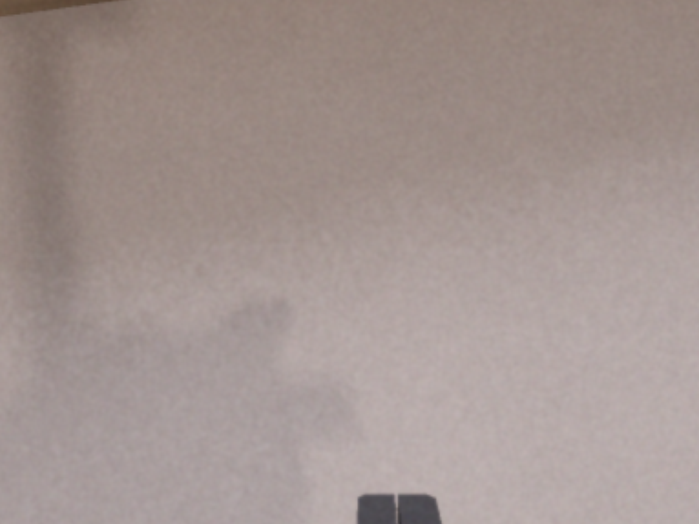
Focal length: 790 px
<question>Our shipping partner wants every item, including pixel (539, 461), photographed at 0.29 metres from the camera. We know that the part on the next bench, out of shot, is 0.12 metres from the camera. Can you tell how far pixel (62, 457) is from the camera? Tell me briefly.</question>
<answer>Along the camera's viewing axis, pixel (62, 457) is 0.202 metres out.</answer>
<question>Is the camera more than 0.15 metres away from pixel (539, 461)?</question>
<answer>yes</answer>
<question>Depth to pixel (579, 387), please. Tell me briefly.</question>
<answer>Seen from the camera, pixel (579, 387) lies at a depth of 0.234 metres.</answer>
